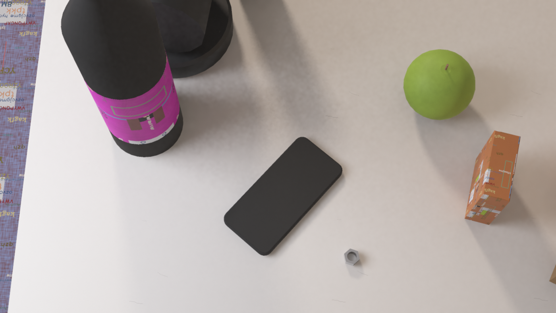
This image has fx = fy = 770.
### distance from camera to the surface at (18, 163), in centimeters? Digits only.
178.4

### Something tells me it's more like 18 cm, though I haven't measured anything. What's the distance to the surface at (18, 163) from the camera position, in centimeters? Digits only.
178.4

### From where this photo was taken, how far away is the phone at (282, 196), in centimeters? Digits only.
89.3

